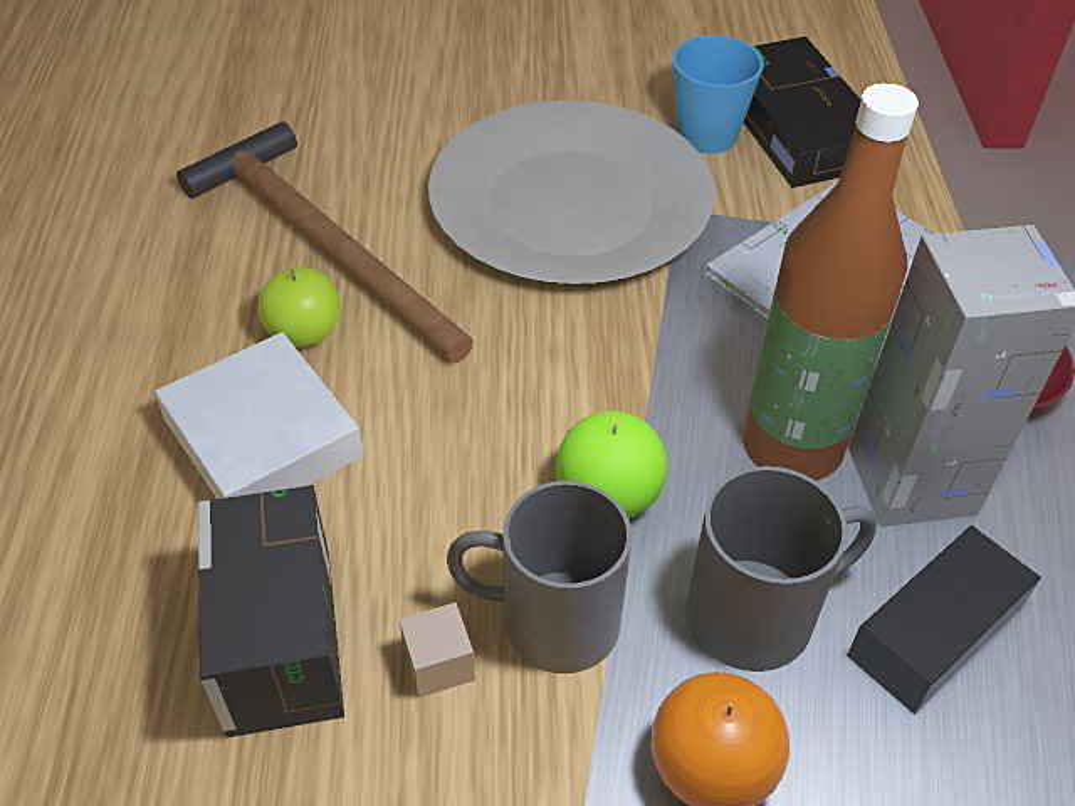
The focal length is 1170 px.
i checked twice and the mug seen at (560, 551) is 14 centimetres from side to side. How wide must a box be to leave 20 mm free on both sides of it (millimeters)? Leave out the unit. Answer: 180
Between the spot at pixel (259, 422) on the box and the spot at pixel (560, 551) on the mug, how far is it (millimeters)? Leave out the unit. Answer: 323
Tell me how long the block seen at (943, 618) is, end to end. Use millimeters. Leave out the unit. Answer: 166
